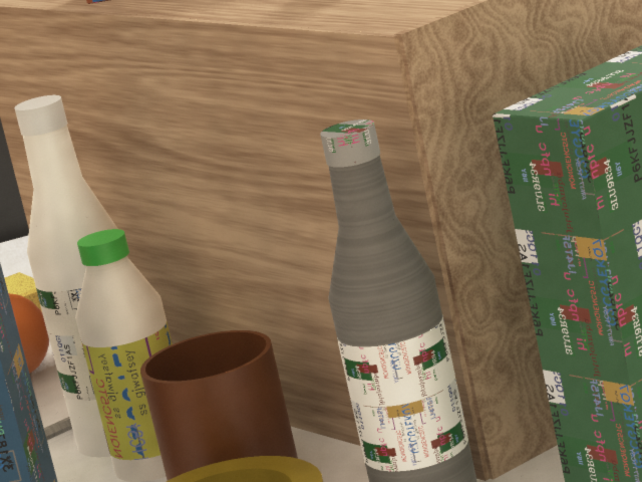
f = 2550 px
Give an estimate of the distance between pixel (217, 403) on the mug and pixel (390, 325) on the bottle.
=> Around 0.14 m.
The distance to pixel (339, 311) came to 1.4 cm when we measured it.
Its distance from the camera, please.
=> 1.4 cm can't be right. It looks like about 1.4 m.
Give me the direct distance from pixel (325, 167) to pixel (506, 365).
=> Around 0.16 m.
